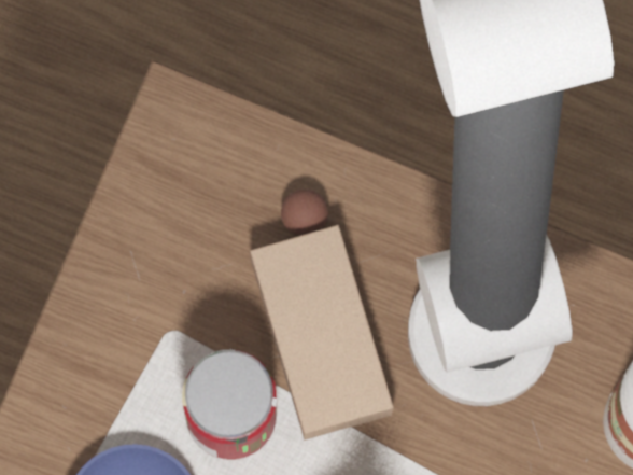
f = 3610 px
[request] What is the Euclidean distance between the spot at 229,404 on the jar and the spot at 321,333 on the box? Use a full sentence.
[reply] A straight line from the spot at 229,404 on the jar to the spot at 321,333 on the box would be 0.13 metres long.
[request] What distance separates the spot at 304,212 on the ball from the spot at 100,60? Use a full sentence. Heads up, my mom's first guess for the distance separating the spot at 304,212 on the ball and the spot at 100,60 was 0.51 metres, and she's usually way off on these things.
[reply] Between the spot at 304,212 on the ball and the spot at 100,60, the distance is 0.91 metres.
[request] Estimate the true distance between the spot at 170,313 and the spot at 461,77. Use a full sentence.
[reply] A straight line from the spot at 170,313 to the spot at 461,77 would be 0.84 metres long.
